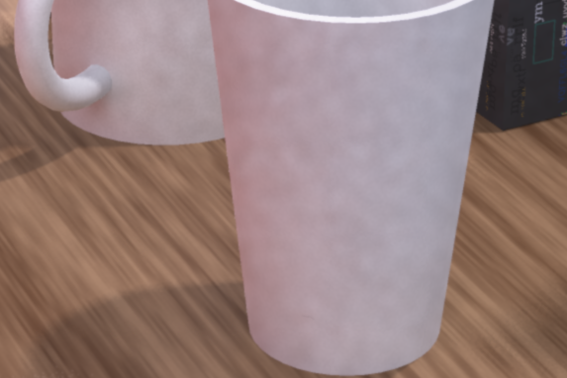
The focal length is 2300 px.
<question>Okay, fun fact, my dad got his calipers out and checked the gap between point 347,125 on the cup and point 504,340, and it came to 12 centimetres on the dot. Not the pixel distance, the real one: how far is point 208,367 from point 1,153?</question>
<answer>18.3 centimetres</answer>
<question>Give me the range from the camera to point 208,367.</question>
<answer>78.8 centimetres</answer>
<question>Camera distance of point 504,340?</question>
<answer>80.4 centimetres</answer>
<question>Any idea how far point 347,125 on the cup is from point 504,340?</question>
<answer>12 centimetres</answer>
